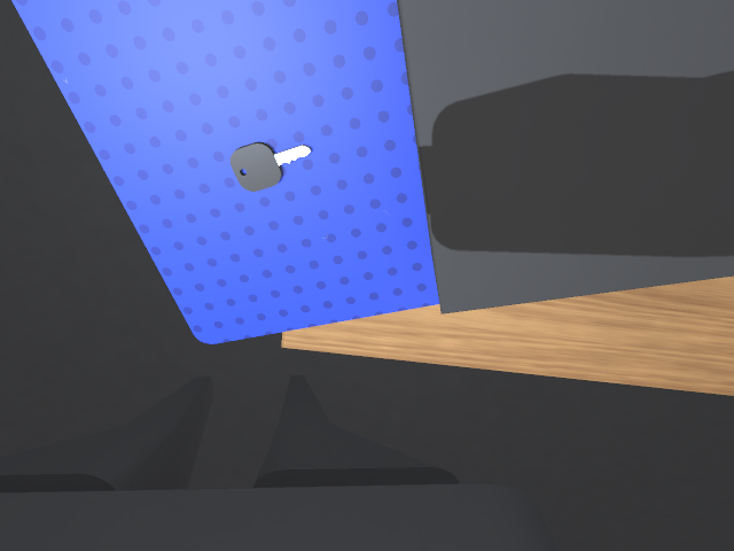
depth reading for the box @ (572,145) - 19.6 cm
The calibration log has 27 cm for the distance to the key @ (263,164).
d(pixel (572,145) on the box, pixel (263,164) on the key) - 16 cm
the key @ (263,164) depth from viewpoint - 27 cm
